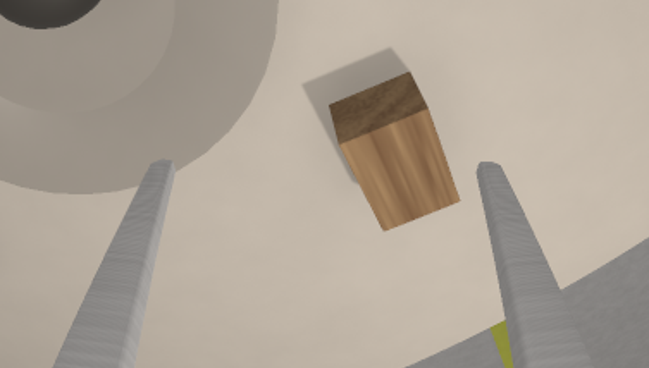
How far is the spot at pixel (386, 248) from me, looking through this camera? 16.6 inches.
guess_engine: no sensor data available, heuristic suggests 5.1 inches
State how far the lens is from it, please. 16.6 inches.
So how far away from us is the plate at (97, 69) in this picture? 11.2 inches.
